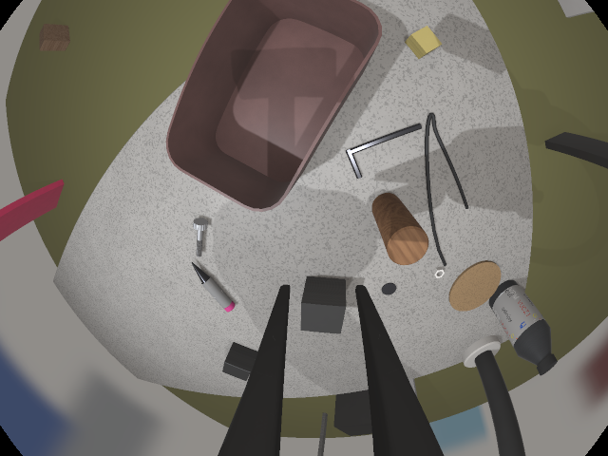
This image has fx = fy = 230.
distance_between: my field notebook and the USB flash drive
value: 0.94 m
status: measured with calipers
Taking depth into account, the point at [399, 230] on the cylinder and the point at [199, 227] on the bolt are 0.22 m apart.
